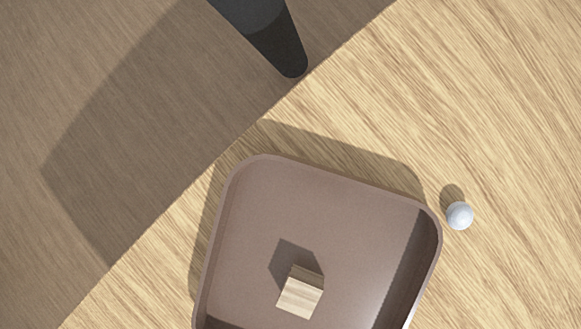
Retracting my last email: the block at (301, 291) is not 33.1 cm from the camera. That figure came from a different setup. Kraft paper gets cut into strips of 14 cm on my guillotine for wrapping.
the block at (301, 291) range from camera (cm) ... 35.5
